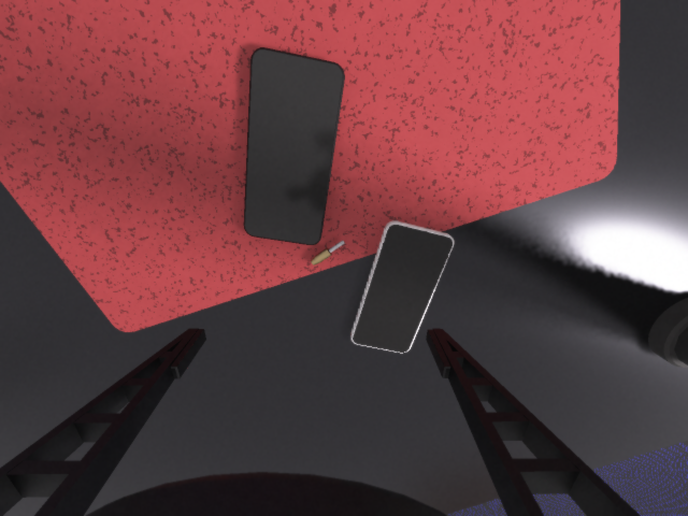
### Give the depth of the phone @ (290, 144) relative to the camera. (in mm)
Approx. 242 millimetres

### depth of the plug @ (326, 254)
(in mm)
Approx. 279 millimetres

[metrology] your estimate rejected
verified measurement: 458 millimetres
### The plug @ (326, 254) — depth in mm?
458 millimetres

